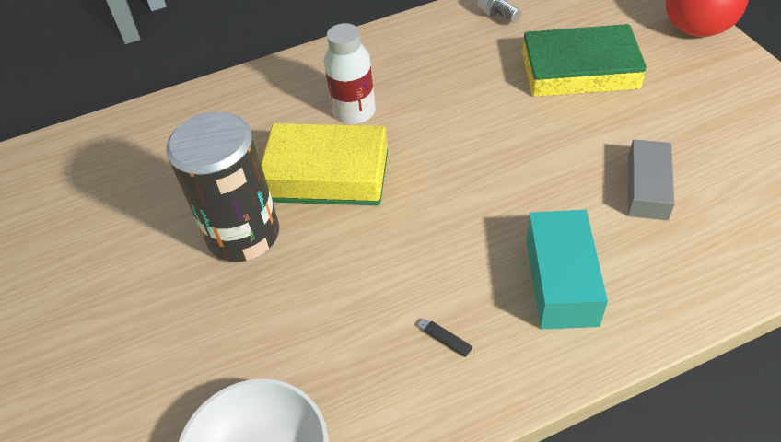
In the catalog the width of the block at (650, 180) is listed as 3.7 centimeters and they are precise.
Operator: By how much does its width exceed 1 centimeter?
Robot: 2.7 centimeters
